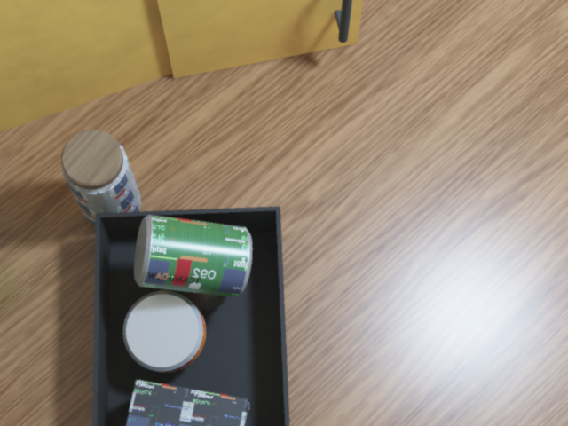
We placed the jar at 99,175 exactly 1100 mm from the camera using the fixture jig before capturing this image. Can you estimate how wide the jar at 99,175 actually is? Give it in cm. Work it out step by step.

Distance = 110.0 cm, as given
Endpoints: (69, 186), (129, 164)
Size in the image = √((129 − 69)² + (186 − 164)²) = 64 px
Focal length ≈ 1070 px
Real size = distance × size in the image / focal length = 110.0 × 64 / 1070 = 6.6 cm
